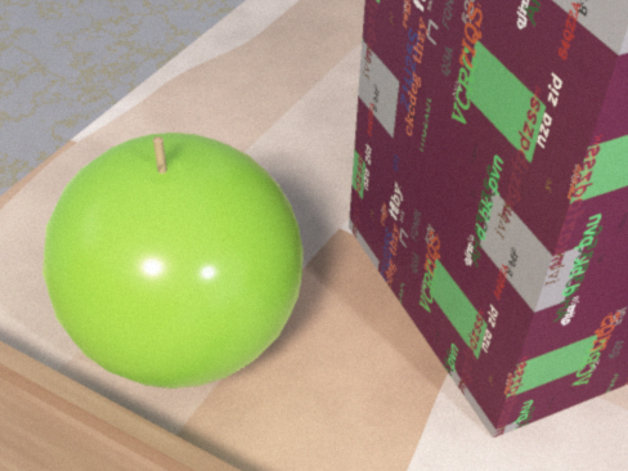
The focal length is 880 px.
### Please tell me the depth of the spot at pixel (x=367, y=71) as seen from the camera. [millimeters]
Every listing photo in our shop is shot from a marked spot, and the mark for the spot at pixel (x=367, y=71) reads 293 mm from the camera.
It's 293 mm away.

